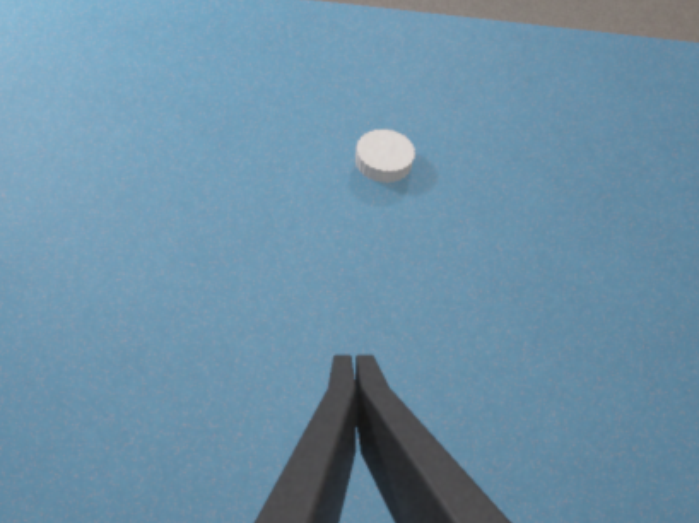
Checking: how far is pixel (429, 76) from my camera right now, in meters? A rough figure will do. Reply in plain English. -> The depth of pixel (429, 76) is 0.47 metres.
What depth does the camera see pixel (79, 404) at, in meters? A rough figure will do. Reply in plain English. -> Relative to the camera, pixel (79, 404) sits at a depth of 0.29 metres.
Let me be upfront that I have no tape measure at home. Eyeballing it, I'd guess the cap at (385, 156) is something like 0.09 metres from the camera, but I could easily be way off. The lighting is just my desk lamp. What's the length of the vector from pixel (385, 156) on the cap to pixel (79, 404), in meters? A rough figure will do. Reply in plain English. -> Measured in 3D, the distance from pixel (385, 156) on the cap to pixel (79, 404) is 0.25 metres.
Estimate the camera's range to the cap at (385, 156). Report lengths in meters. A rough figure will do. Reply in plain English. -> The camera sees the cap at (385, 156) at a depth of 0.4 metres.
